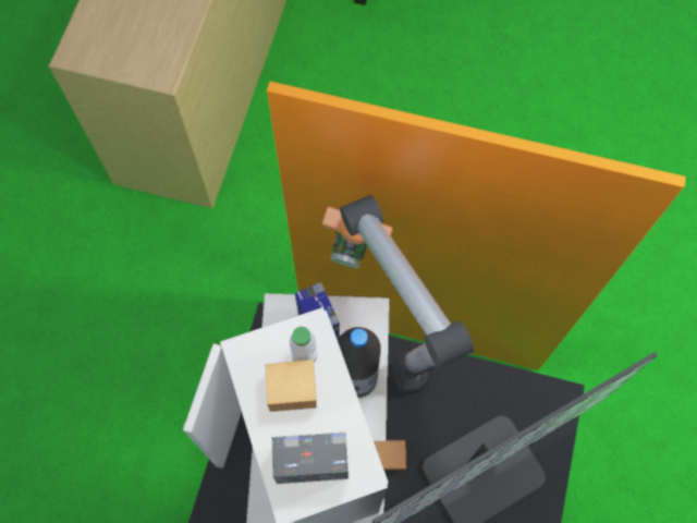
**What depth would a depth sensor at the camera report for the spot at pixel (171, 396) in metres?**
2.68m

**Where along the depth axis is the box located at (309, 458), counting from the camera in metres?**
1.38m

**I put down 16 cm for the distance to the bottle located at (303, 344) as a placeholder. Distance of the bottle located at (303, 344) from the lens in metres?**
1.41m

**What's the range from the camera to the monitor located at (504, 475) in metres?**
1.83m

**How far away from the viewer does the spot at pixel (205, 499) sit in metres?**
1.82m

